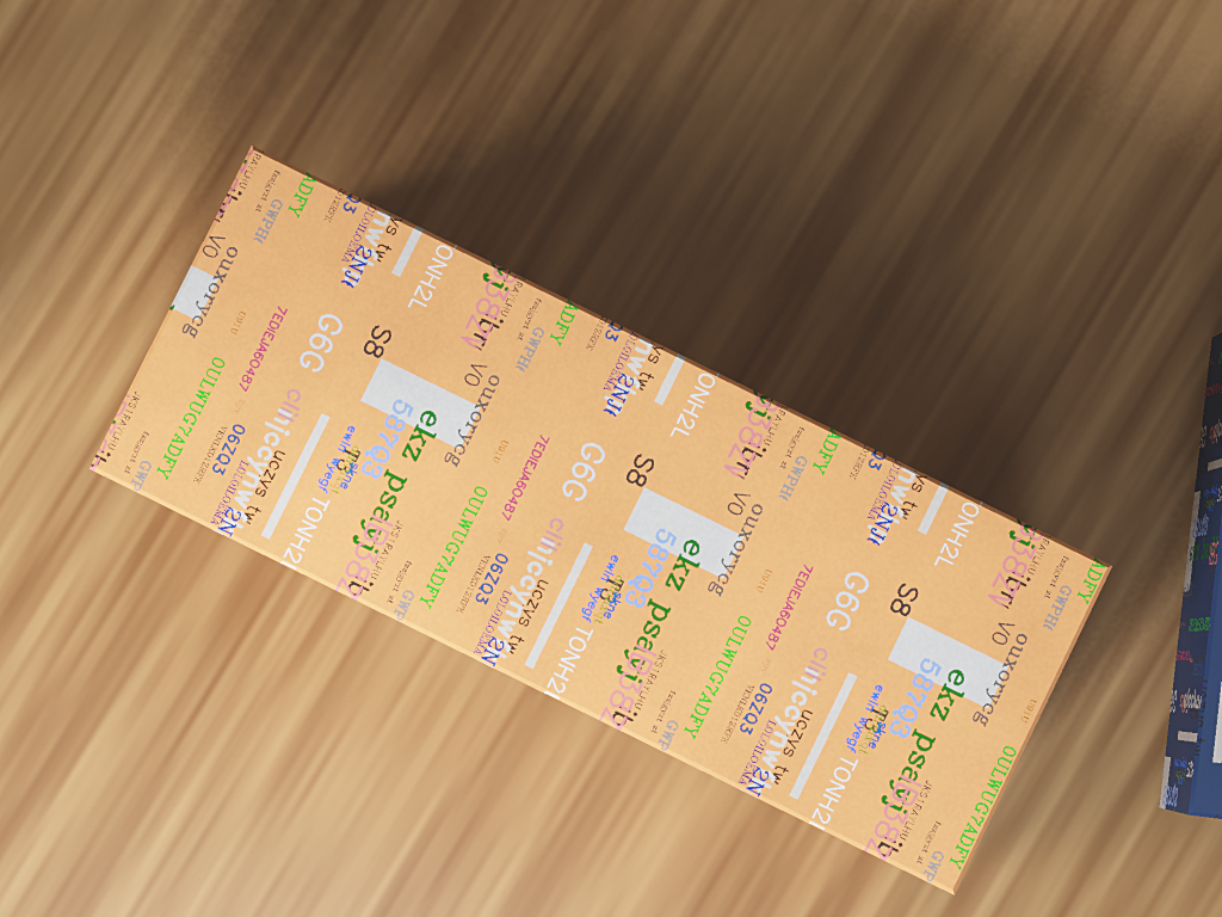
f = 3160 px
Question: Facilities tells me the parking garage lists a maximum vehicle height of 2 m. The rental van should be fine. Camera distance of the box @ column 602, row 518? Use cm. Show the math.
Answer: Physical size: about 6.6 cm
Edges: (522, 681), (681, 356)
Size in the image = sqrt((681 - 522)^2 + (681 - 356)^2) = 362 px
Distance = focal length * physical size / size in the image = 3160 * 6.6 / 362 = 57.6 cm
